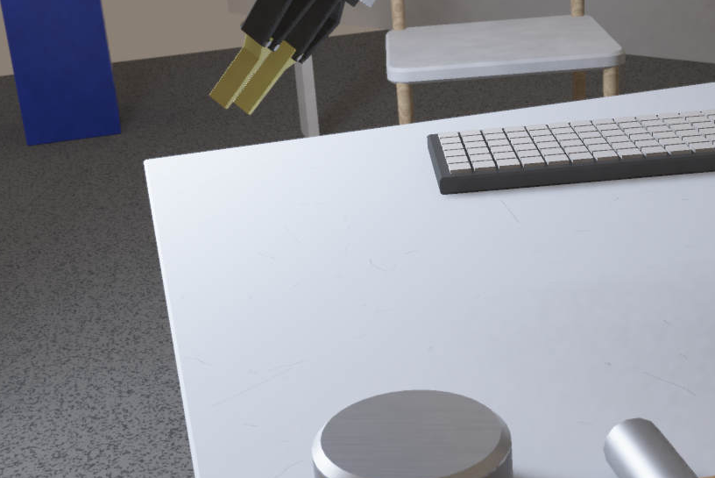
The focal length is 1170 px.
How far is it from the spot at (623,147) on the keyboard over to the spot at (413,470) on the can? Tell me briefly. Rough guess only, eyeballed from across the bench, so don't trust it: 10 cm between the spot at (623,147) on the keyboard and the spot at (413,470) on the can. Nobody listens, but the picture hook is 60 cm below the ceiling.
Roughly 51.6 cm in a straight line.

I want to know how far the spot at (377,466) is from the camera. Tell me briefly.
47.6 cm or so.

